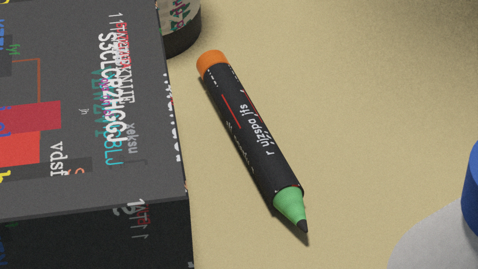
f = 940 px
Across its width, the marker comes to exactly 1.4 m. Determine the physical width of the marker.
I think there's been a mix-up: it looks like 1.4cm, not 1.4 m.
